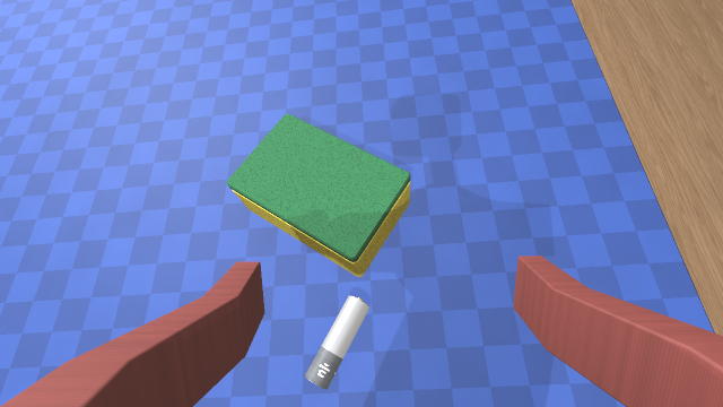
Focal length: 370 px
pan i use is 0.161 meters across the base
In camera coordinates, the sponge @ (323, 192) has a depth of 0.222 meters.
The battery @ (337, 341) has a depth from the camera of 0.207 meters.
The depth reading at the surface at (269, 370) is 0.218 meters.
